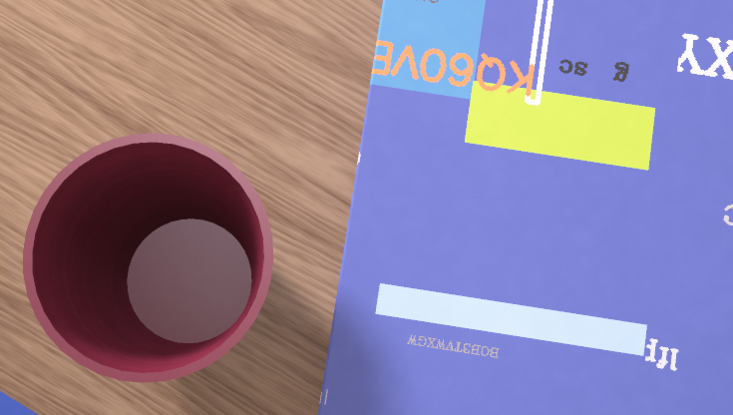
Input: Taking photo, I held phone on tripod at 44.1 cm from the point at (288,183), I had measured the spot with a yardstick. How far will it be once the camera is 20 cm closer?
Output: 24.1 cm
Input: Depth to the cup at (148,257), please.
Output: 43.1 cm
